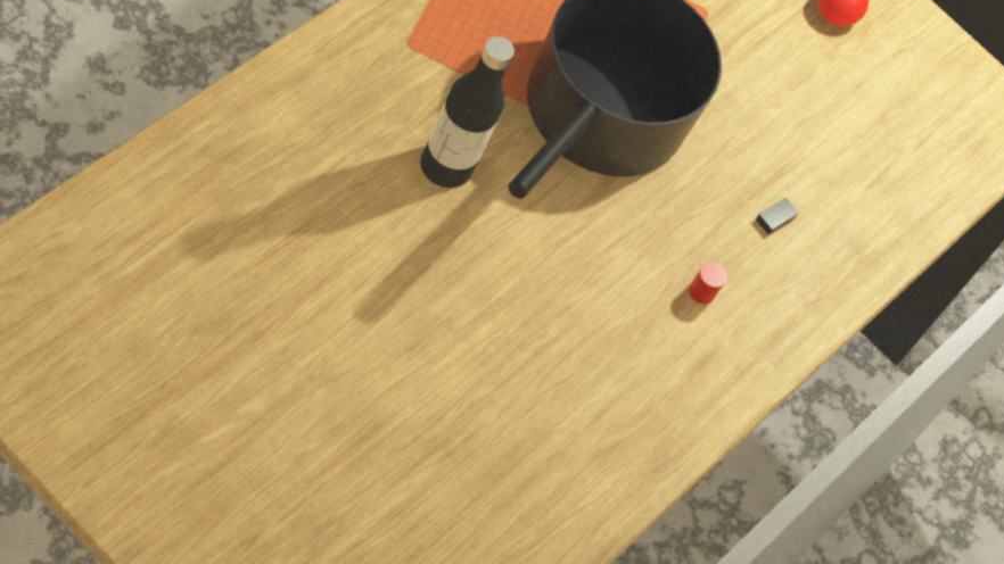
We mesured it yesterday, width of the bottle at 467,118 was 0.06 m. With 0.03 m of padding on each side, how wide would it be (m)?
Going by the figure you gave, it's 0.12 m.

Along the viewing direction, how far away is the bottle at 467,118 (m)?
That's 2.65 m.

